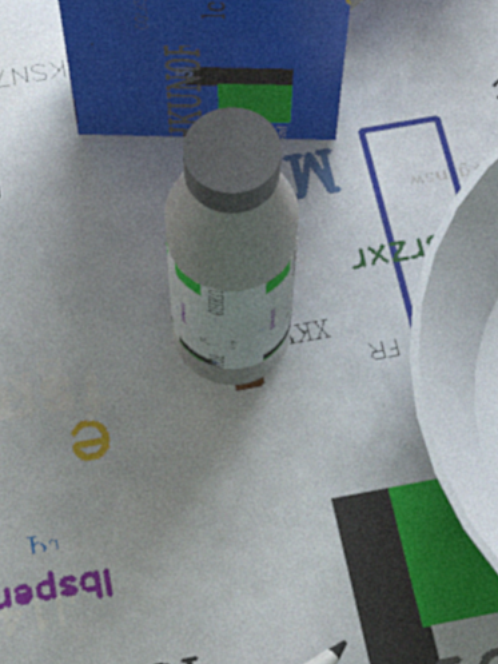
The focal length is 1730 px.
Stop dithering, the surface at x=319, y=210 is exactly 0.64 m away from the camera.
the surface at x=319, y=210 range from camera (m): 0.64
